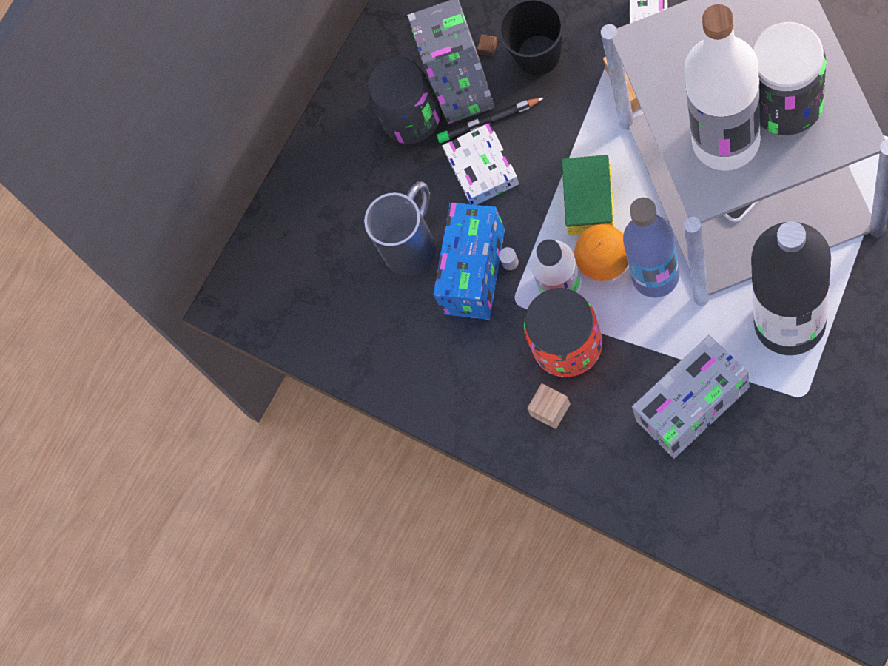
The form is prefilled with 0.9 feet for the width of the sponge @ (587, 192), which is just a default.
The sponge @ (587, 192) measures 0.2 feet across.
